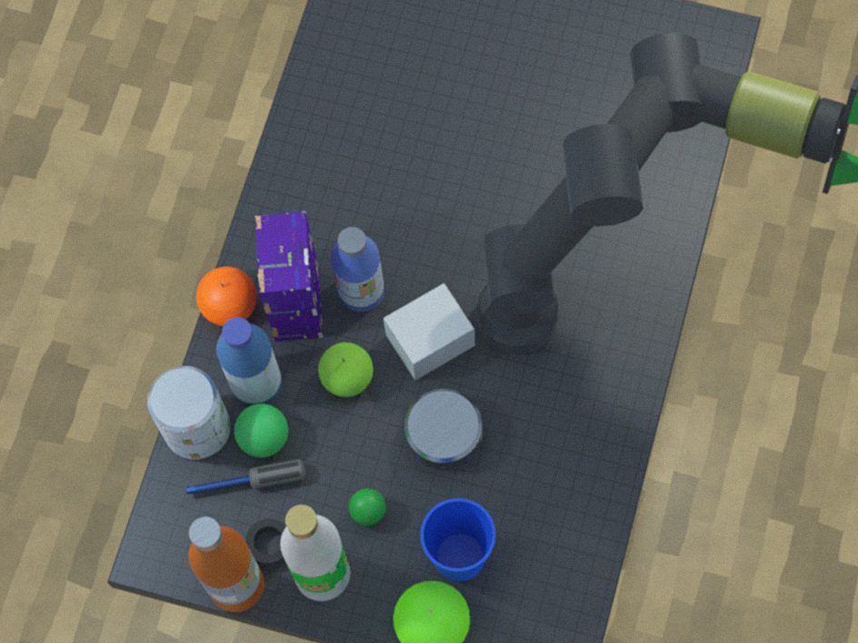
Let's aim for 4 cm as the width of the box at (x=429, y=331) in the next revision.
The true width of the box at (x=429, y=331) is 8 cm.
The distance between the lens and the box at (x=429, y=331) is 206 cm.
